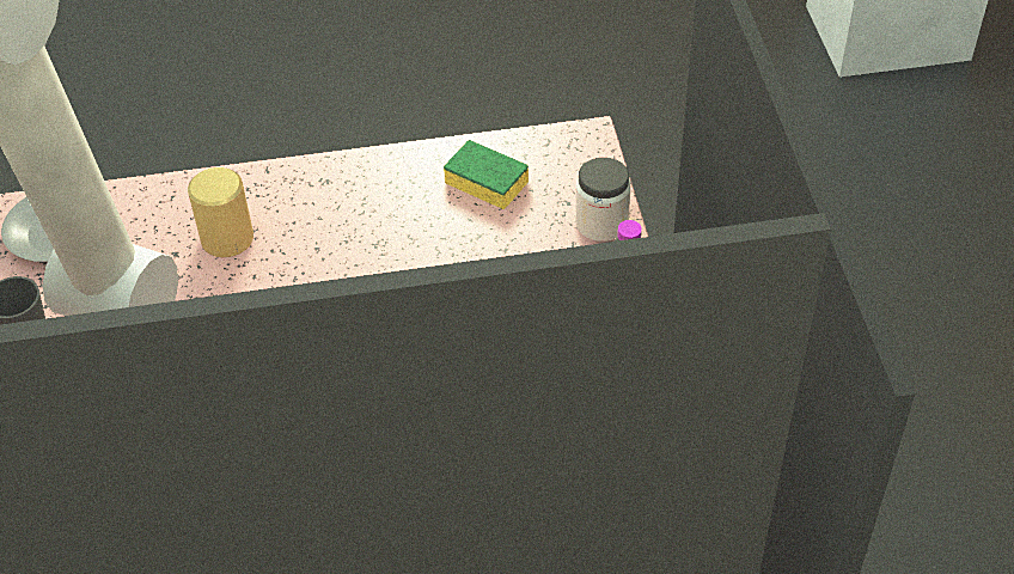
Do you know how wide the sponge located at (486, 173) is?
0.08 meters.
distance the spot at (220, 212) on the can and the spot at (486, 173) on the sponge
0.38 meters.
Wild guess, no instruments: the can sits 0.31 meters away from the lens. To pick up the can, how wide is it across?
0.07 meters.
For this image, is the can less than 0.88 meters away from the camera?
Nope.
